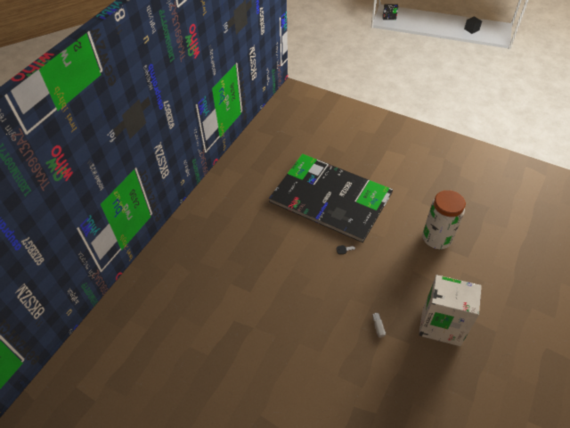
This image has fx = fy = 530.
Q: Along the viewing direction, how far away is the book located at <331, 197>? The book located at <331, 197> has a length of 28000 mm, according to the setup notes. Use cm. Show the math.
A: 28000 mm can't be right, so I'll go by the picture.
Real span ≈ 23.9 cm
Opposite edges: (285, 175), (377, 216)
Span in pixels = √((377 - 285)² + (216 - 175)²) = 101 px
Distance from the camera = focal length × real span / span in pixels = 530 × 23.9 / 101 = 125.4 cm
